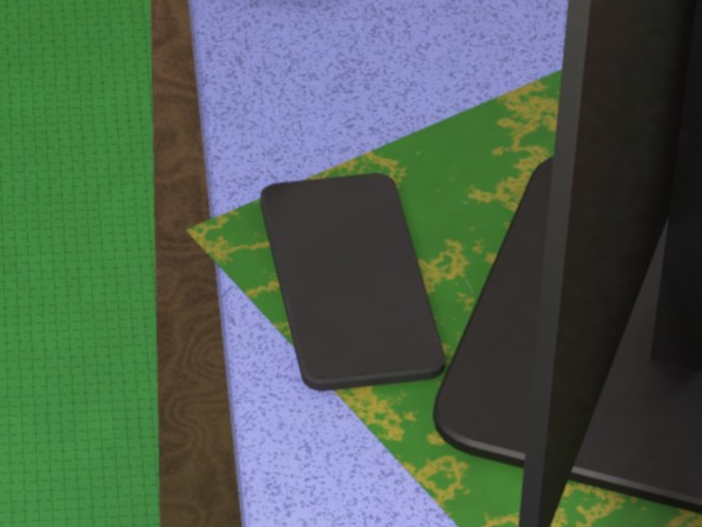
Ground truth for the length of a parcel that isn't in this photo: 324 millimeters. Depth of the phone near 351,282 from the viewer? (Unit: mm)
1609
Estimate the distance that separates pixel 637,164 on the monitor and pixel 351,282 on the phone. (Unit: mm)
269
